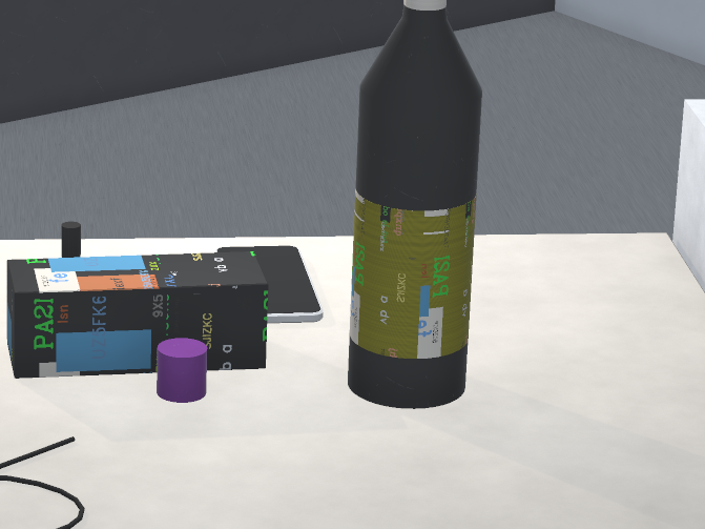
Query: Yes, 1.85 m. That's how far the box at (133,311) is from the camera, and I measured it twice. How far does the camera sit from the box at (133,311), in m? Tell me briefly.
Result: I'll go with the given 1.85 m.
